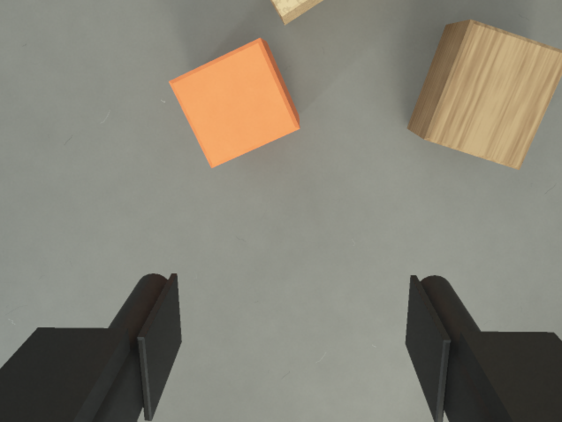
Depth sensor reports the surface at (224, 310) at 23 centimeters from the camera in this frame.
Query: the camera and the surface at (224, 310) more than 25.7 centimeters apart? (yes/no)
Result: no
